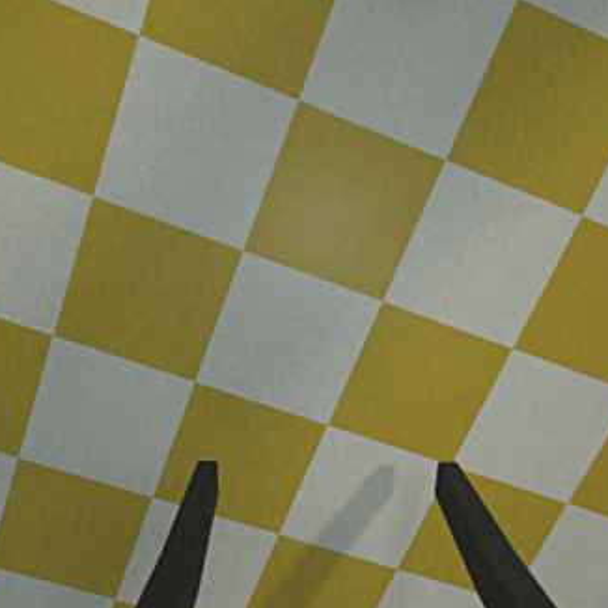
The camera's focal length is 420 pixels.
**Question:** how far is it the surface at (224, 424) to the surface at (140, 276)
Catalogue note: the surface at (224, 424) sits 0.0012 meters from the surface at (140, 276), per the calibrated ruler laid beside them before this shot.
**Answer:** About 0.045 meters, going by the photo. Is 0.0012 meters a typo?

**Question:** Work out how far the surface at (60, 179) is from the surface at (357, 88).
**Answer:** Close to 0.072 meters.

